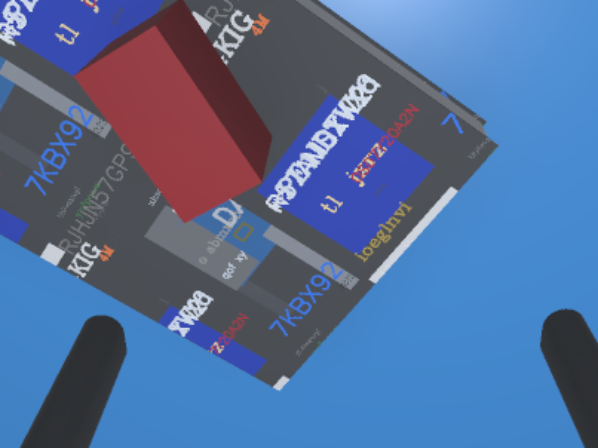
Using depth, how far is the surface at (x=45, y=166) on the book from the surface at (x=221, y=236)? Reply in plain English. The segment joining the surface at (x=45, y=166) on the book and the surface at (x=221, y=236) has a length of 73 millimetres.
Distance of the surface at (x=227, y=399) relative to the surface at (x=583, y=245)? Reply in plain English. The vector from the surface at (x=583, y=245) to the surface at (x=227, y=399) has a length of 186 millimetres.
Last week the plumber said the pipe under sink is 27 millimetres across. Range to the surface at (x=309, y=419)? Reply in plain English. Measured from the camera, the surface at (x=309, y=419) is 372 millimetres away.
